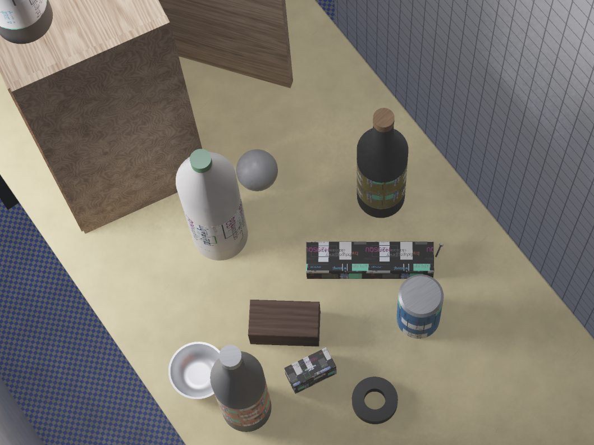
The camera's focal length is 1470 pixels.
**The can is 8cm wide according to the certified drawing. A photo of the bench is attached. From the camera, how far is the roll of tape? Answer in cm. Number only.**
276

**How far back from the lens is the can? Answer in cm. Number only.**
267

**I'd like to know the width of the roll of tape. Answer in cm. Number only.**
8

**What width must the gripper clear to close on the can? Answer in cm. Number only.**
8

